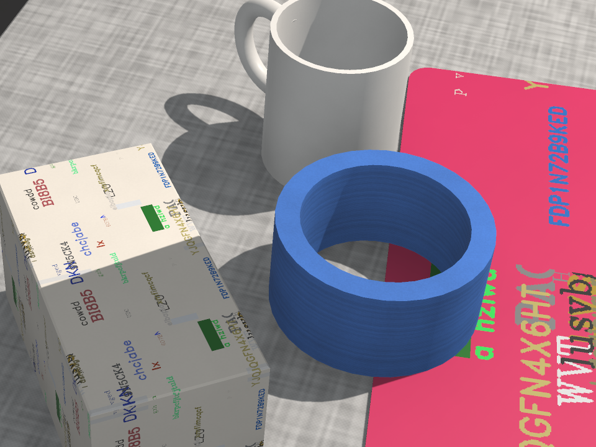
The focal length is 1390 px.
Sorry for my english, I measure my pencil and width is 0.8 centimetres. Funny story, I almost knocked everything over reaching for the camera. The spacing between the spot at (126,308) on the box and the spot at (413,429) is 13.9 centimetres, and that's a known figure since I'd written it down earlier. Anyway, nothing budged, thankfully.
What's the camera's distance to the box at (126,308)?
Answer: 53.1 centimetres.
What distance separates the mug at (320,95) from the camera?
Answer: 65.3 centimetres.
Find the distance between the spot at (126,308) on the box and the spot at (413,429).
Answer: 13.9 centimetres.
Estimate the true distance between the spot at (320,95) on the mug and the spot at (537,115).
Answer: 15.6 centimetres.
